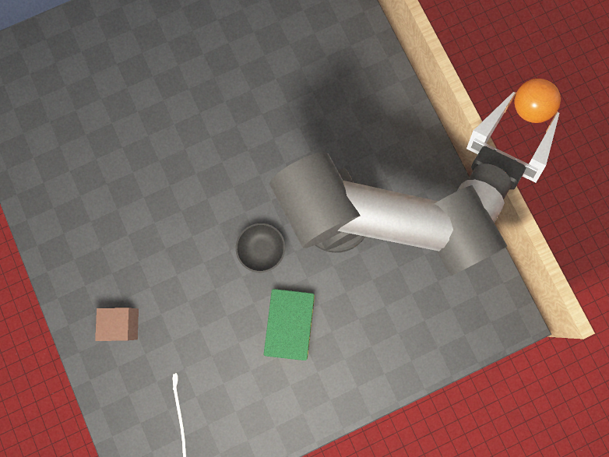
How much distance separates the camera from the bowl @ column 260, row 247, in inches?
43.1 in
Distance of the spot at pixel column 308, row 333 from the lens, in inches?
41.1 in
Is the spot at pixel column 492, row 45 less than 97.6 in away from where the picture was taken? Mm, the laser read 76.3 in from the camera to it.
yes
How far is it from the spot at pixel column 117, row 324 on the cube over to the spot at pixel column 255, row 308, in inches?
8.9 in
